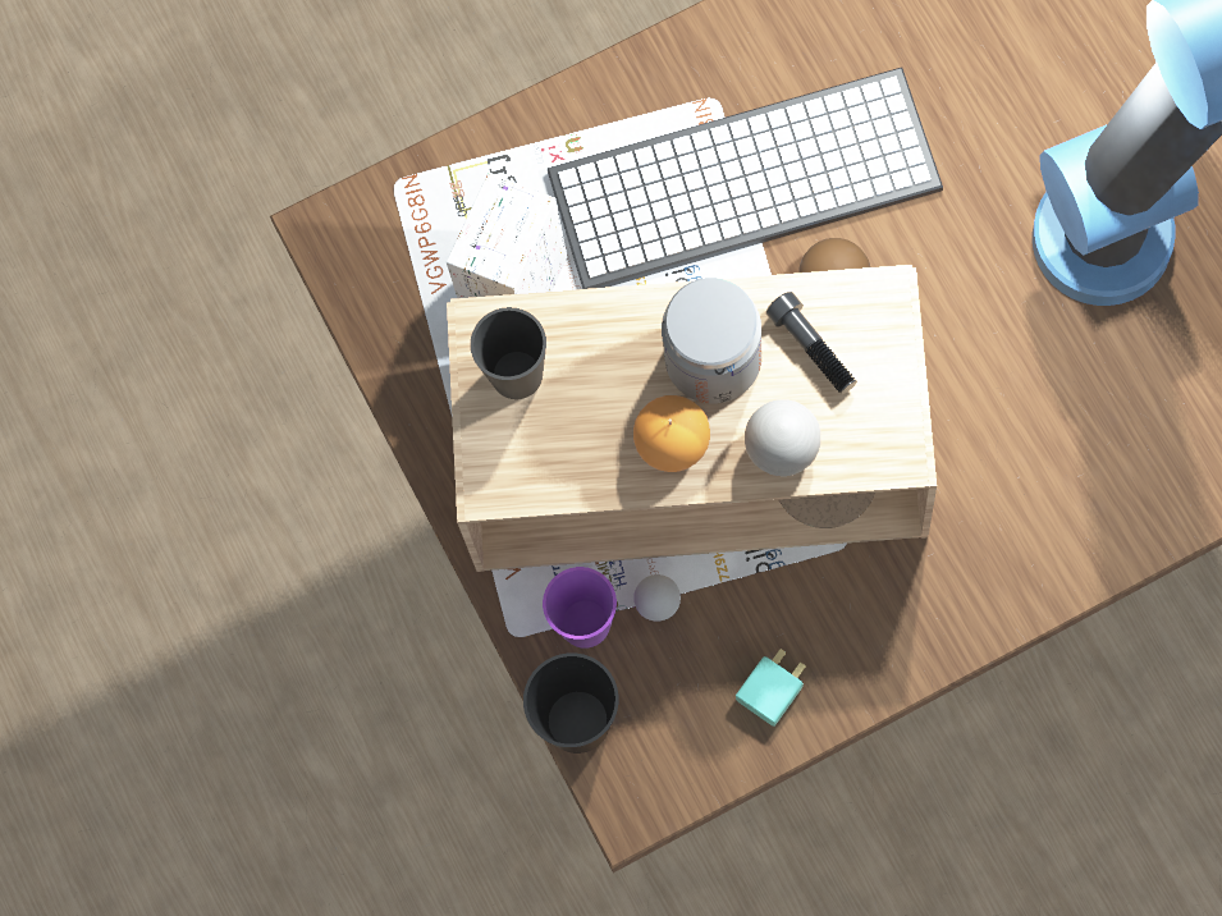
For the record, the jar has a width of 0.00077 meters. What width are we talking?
About 0.08 meters, going by the photo. Is 0.00077 meters a typo?
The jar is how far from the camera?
Depth: 2.69 meters.
